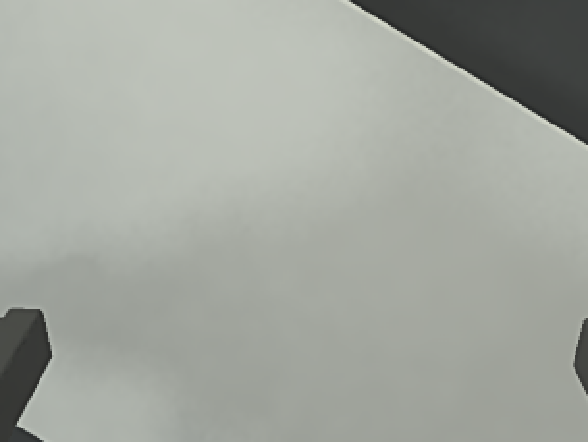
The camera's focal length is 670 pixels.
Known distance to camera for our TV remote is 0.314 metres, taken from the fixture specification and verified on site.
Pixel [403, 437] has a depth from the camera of 0.125 metres.
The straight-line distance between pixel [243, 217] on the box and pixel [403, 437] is 0.05 metres.
